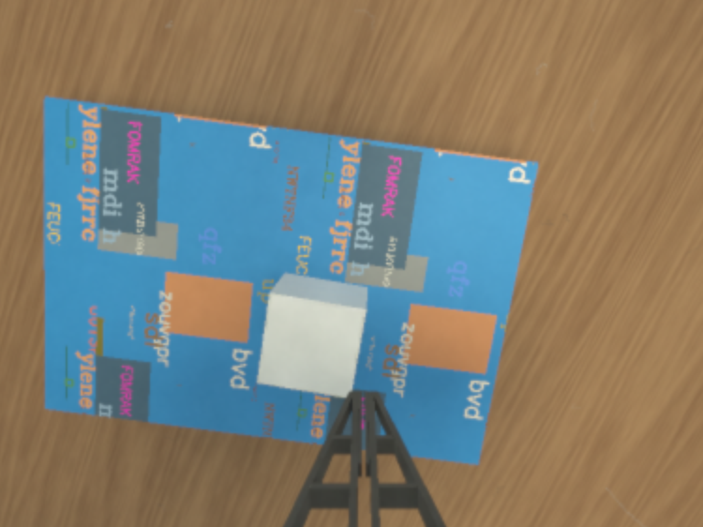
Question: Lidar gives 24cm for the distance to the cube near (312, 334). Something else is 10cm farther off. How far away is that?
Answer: 34cm

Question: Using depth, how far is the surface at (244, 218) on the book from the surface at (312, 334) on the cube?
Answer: 7.6cm

